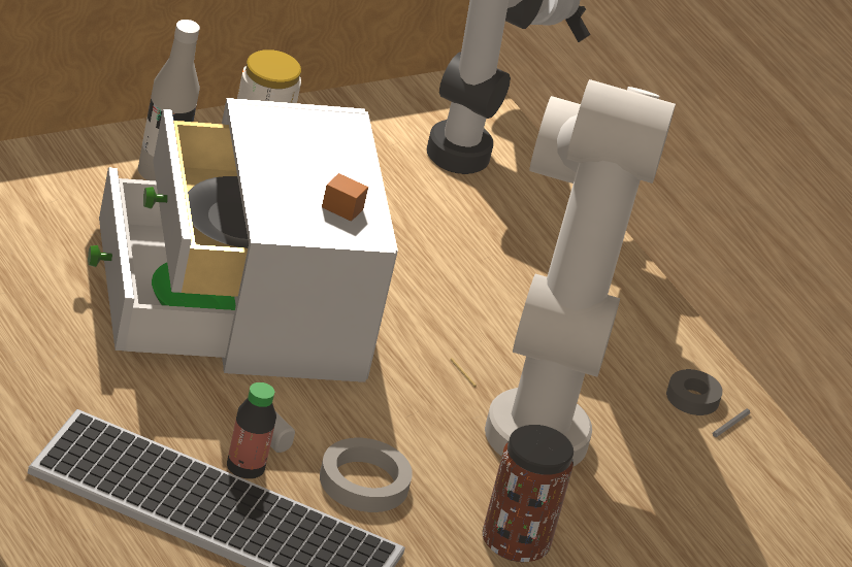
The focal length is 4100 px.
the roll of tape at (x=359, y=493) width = 0.11 m
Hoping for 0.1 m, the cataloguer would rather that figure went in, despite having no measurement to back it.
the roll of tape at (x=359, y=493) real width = 0.11 m
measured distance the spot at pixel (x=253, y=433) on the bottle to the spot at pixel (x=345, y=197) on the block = 0.33 m
